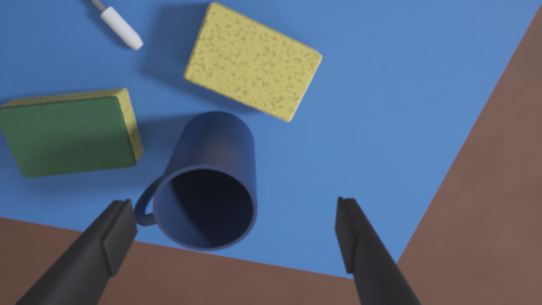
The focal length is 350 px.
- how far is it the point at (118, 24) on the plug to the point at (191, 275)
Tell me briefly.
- Somewhere around 0.296 metres.
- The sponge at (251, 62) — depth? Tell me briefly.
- Approximately 0.29 metres.
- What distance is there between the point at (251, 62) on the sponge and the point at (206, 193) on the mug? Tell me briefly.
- Looks like 0.132 metres.
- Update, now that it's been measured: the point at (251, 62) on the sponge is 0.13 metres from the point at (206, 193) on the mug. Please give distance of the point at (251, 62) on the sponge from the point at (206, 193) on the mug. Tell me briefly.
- It comes to 0.13 metres.
